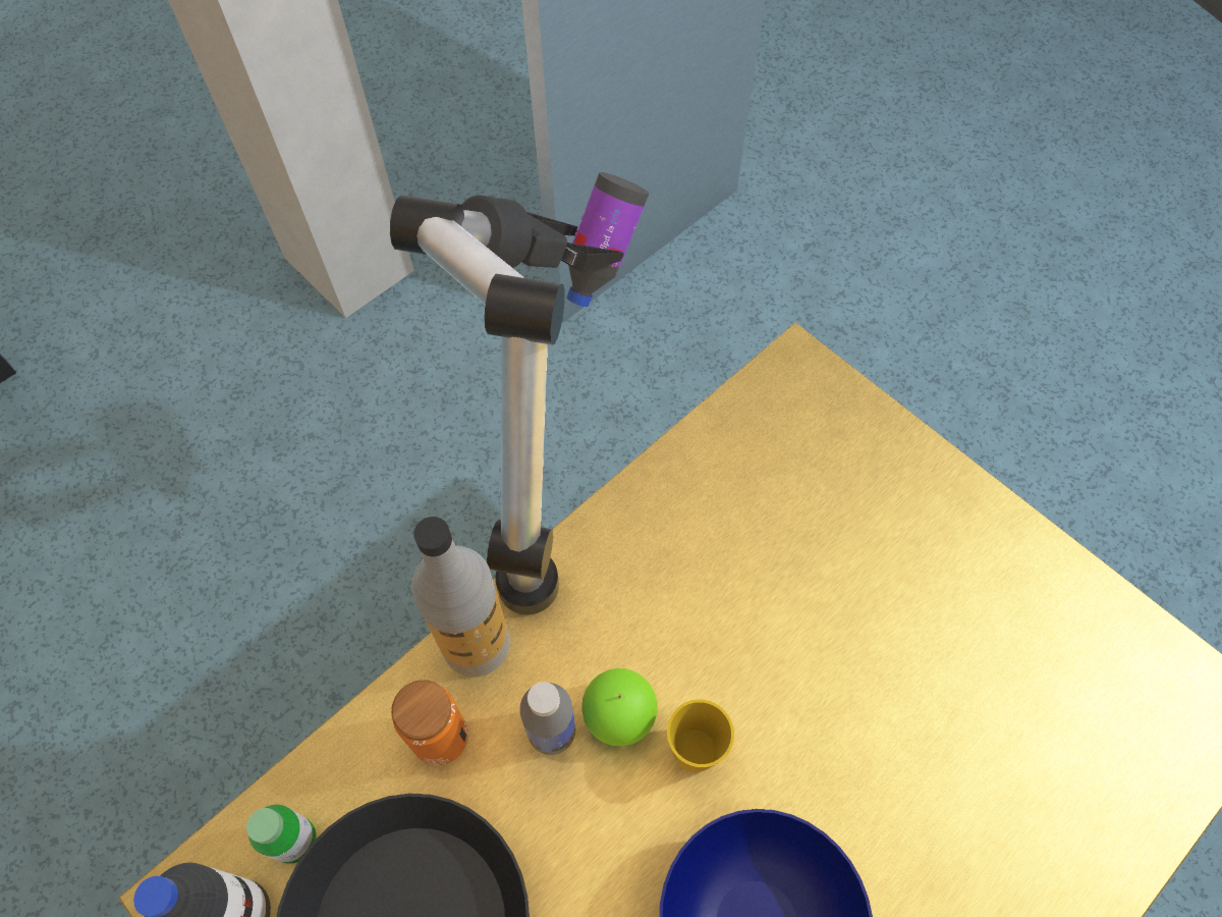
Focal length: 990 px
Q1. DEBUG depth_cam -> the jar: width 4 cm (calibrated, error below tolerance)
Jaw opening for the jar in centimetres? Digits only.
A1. 4

